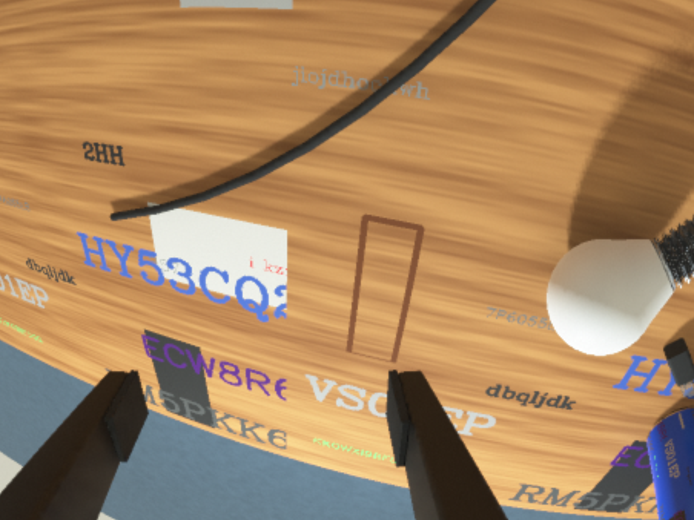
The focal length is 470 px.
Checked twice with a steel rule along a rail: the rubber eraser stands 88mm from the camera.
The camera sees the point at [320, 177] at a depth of 224mm.
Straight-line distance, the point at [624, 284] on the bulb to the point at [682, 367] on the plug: 107mm.
